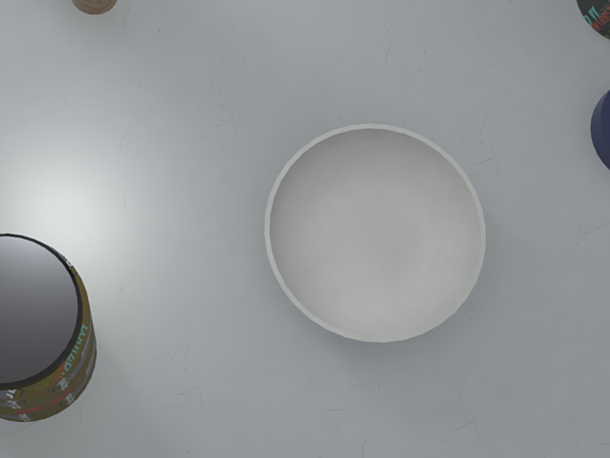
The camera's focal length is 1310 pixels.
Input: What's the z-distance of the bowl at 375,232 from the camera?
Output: roughly 31.7 inches
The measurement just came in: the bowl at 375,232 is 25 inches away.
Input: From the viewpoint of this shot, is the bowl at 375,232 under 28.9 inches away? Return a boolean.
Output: true
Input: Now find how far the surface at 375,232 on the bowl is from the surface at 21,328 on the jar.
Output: roughly 8.1 inches
